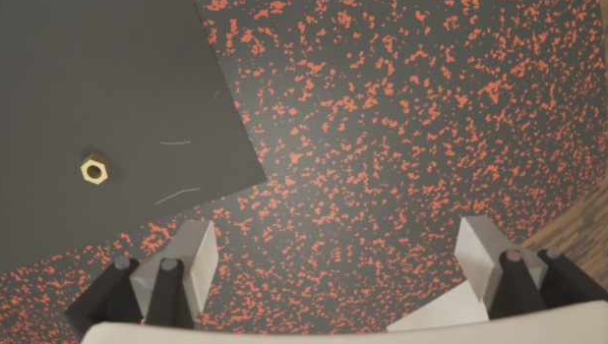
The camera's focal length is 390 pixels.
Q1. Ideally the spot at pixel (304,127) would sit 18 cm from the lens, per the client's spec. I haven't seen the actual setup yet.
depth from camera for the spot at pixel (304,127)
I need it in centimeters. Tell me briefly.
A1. Relative to the camera, the spot at pixel (304,127) sits at a depth of 24.3 cm.

